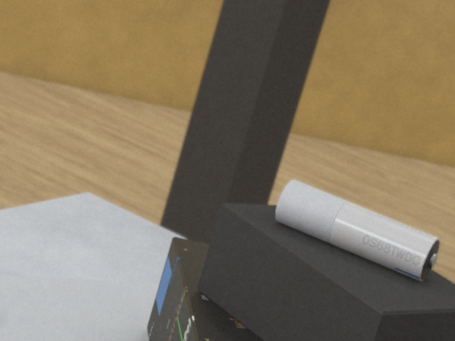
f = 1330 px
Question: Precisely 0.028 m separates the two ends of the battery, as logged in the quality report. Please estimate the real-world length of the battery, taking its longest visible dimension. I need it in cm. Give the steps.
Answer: Real span = 2.8 cm (your figure)
So the length is 2.8 cm.
